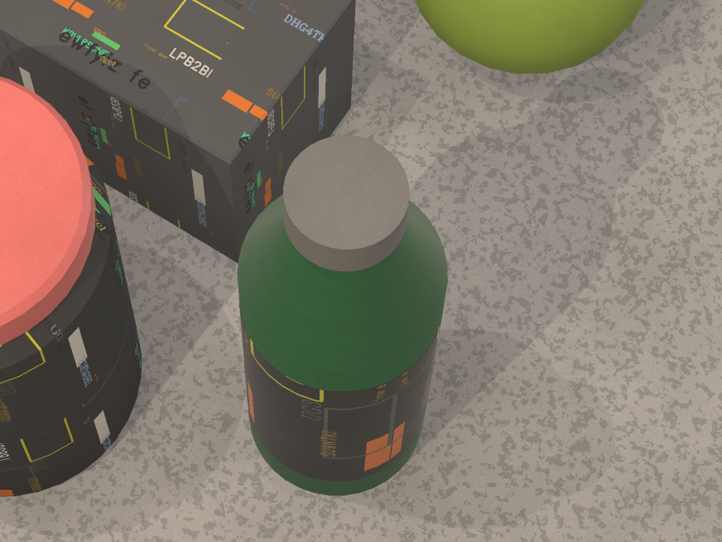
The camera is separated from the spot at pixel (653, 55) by 65 centimeters.
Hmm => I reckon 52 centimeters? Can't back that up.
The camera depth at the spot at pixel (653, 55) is 65 centimeters.
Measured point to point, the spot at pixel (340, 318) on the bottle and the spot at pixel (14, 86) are 11 centimeters apart.
